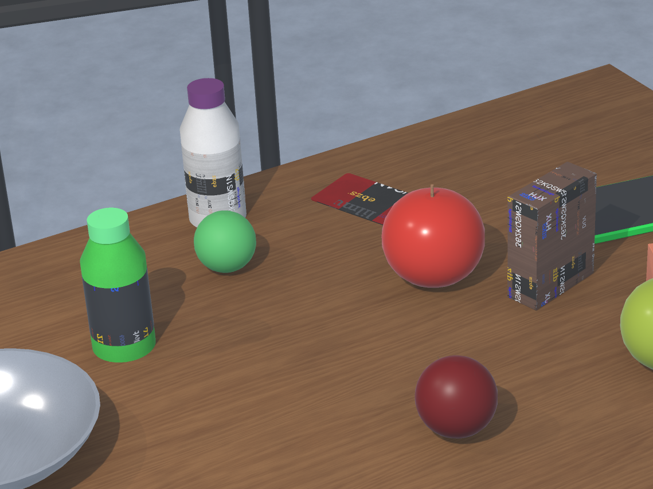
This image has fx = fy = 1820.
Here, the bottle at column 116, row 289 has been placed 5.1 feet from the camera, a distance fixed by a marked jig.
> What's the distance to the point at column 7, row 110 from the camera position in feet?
11.8 feet
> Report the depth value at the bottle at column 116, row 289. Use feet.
5.1 feet
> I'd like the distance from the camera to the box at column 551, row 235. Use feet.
5.3 feet
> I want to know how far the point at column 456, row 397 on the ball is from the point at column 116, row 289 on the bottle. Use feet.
1 foot
